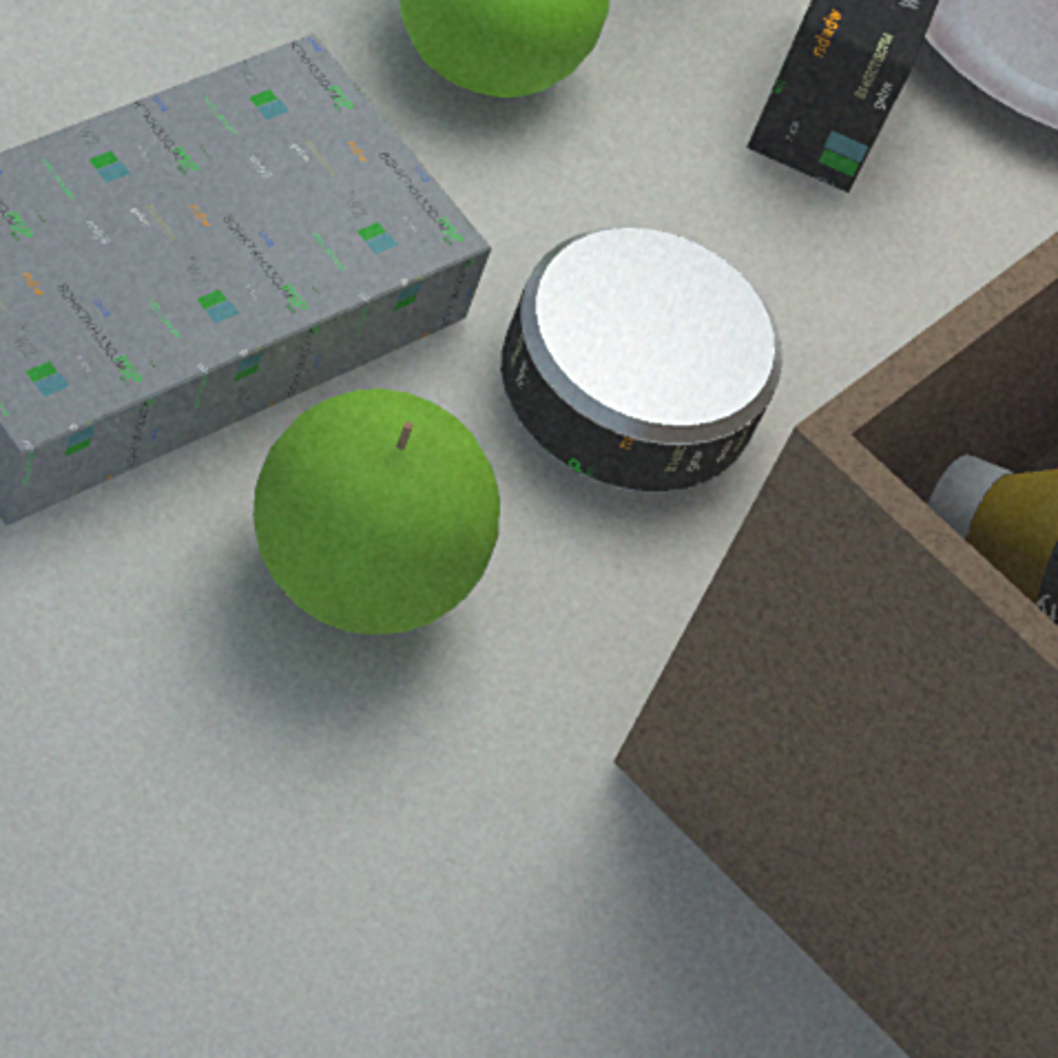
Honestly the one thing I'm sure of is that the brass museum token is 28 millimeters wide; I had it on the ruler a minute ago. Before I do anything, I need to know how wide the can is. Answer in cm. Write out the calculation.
Depth ≈ 93.2 cm
Edge pixels: (520, 300), (759, 419)
Size in pixels = √((759 - 520)² + (419 - 300)²) = 267 px
Focal length ≈ 3010 px
Physical size = depth × size in pixels / focal length = 93.2 × 267 / 3010 = 8.3 cm
